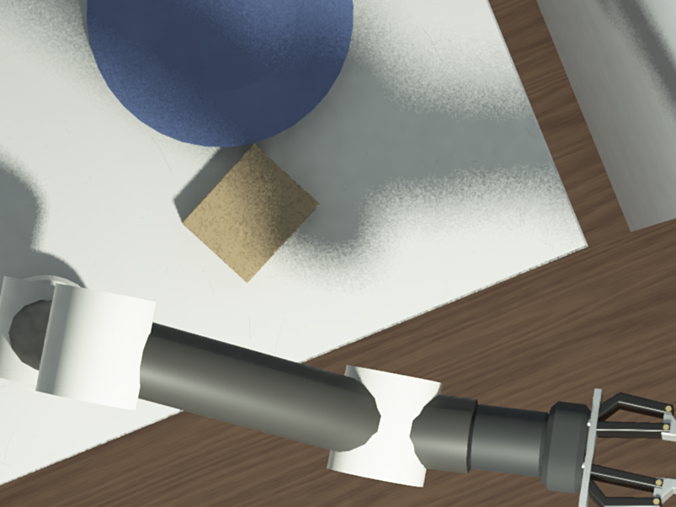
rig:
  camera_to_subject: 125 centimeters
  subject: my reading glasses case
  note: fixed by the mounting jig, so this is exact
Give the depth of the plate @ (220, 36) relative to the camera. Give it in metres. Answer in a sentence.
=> Along the camera's viewing axis, the plate @ (220, 36) is 3.68 meters out.
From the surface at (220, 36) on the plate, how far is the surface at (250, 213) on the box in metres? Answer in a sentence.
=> The distance from the surface at (220, 36) on the plate to the surface at (250, 213) on the box is 0.16 meters.
